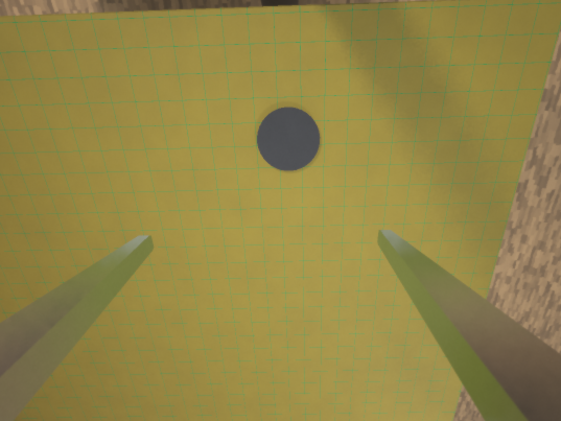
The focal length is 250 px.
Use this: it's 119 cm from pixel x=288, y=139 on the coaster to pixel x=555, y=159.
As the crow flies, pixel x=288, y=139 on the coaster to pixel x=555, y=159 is 119 cm.
